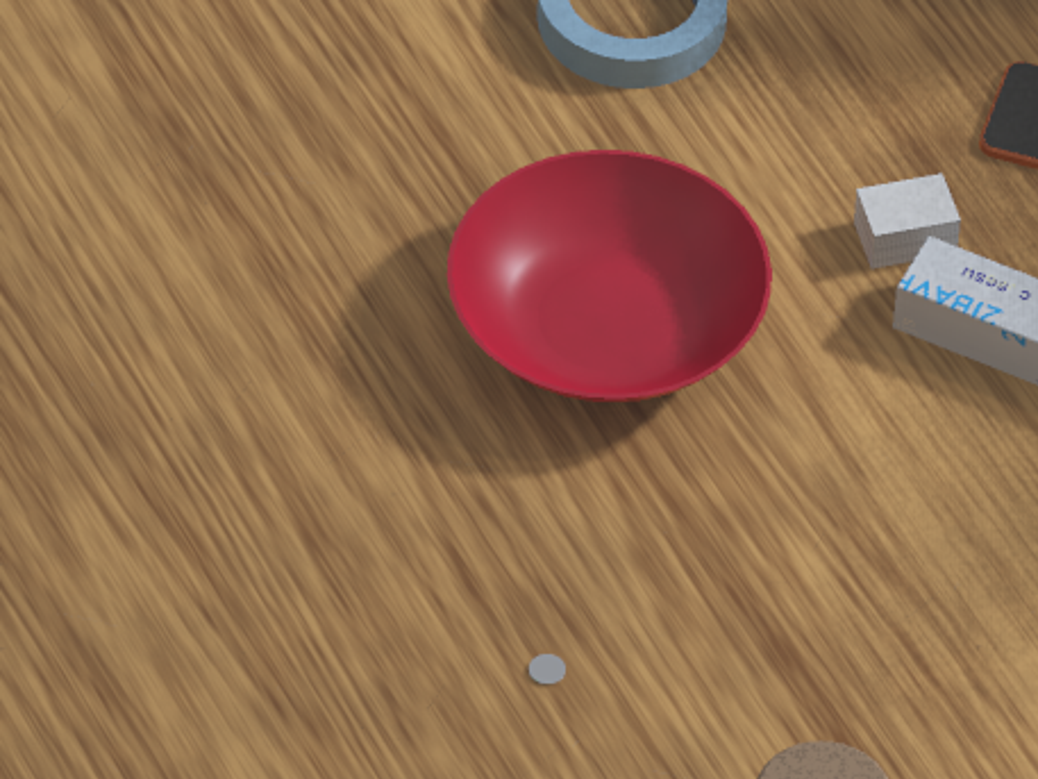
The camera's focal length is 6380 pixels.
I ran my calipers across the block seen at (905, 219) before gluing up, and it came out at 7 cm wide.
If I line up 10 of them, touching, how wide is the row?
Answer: It works out to 70 cm.
